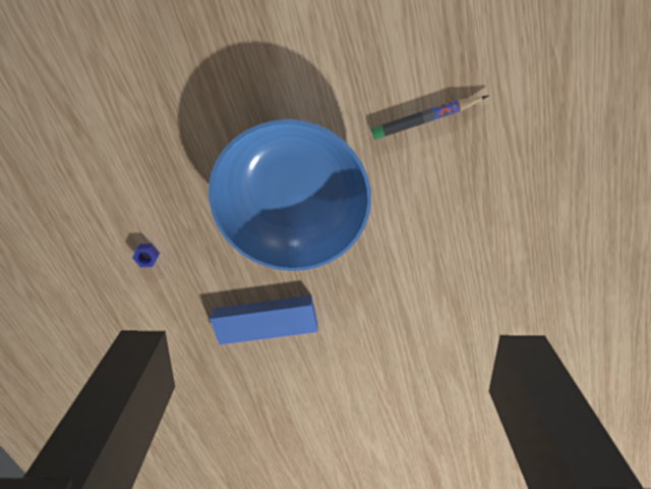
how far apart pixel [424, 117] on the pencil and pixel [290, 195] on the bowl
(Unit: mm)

125mm

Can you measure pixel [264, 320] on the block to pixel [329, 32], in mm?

256mm

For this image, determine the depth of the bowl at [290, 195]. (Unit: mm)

403mm

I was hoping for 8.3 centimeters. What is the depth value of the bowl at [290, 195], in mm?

403mm

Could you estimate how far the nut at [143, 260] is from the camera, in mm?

435mm

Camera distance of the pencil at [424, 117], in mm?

366mm

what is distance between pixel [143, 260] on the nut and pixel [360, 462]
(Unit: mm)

351mm

